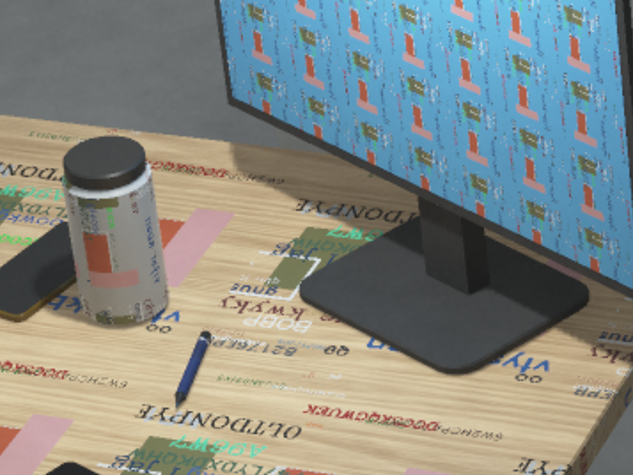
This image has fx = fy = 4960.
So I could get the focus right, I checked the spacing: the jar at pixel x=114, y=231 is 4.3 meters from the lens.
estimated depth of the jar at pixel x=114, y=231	4.3 meters
